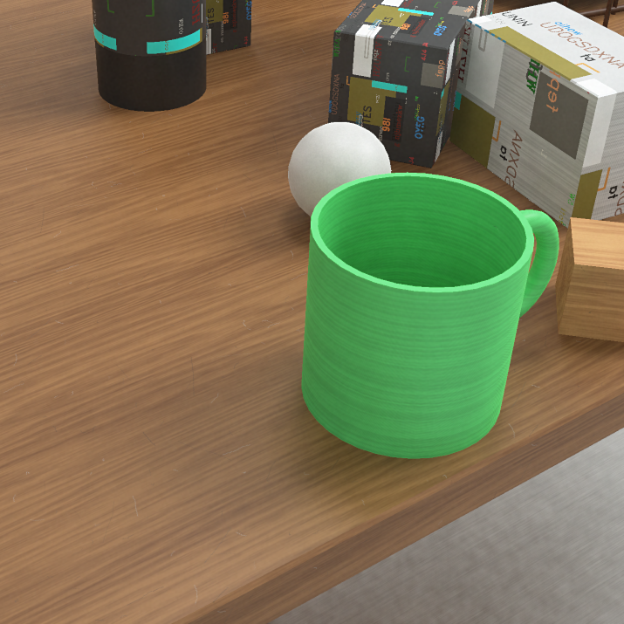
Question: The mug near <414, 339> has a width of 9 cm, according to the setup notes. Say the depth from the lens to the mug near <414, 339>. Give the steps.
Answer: Real size = 9.0 cm (from the question)
Edge pixels: (308, 274), (511, 352)
Apparent size = sqrt((511 - 308)**2 + (352 - 274)**2) = 217 px
Focal length ~ 1080 px
Distance from the camera = focal length * real size / apparent size = 1080 * 9.0 / 217 = 44.8 cm
